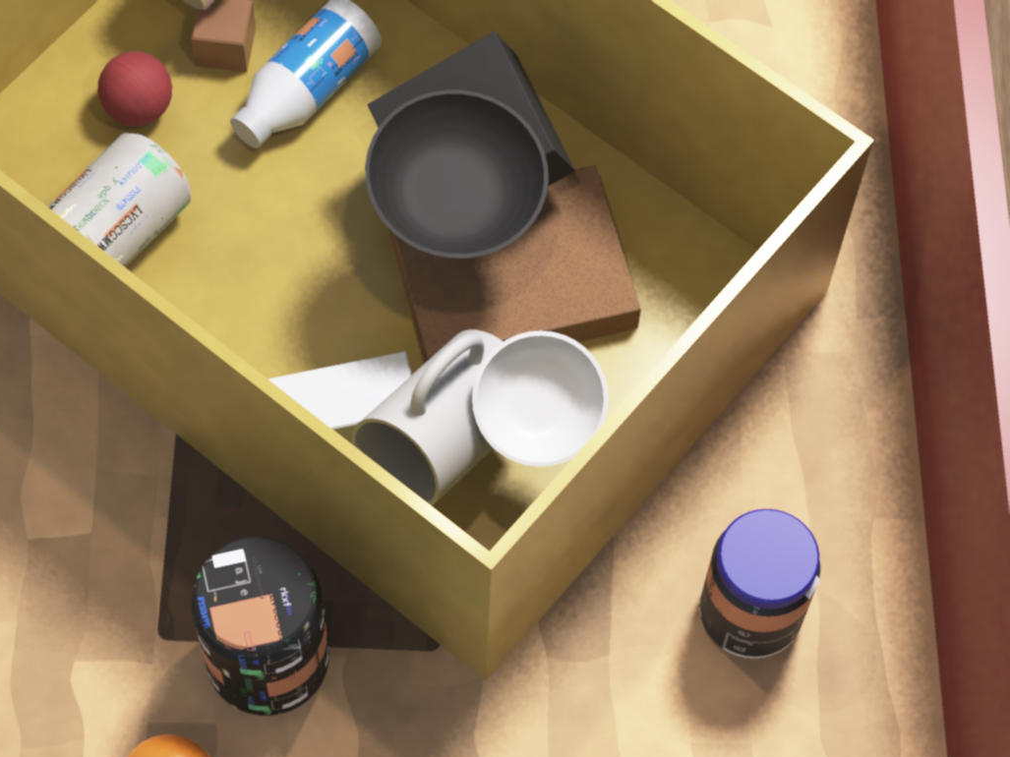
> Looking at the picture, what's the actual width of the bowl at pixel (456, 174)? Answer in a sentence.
The span of the bowl at pixel (456, 174) from edge to edge is 0.13 m.
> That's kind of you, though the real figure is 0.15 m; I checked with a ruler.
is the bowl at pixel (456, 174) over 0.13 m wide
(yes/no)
yes
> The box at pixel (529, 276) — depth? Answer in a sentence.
The camera sees the box at pixel (529, 276) at a depth of 2.22 m.
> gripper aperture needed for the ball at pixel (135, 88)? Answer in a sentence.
The ball at pixel (135, 88) has a width of 0.07 m.
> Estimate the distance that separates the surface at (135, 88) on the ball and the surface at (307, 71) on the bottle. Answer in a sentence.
The distance from the surface at (135, 88) on the ball to the surface at (307, 71) on the bottle is 0.15 m.
